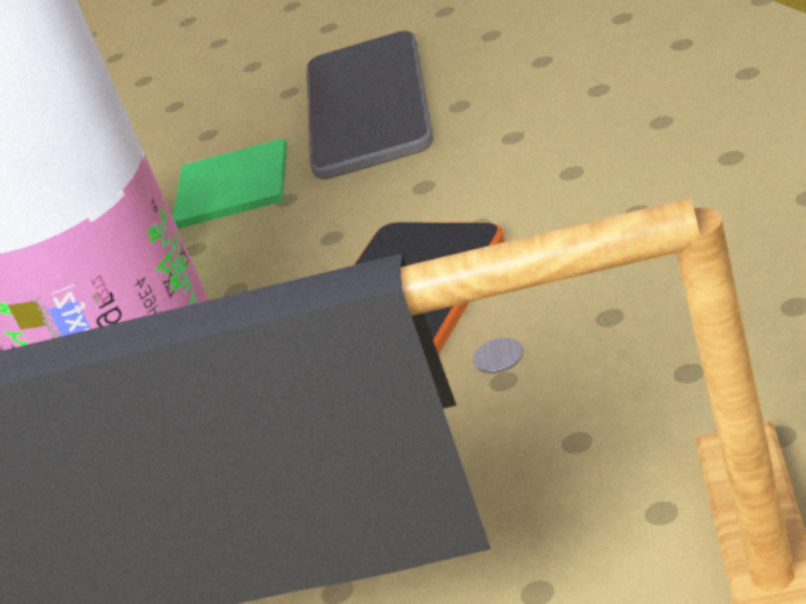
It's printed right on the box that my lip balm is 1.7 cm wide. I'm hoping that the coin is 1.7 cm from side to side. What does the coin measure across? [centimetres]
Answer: About 2.2 cm.
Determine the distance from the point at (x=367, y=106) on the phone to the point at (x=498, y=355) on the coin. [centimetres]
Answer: About 25.9 cm.
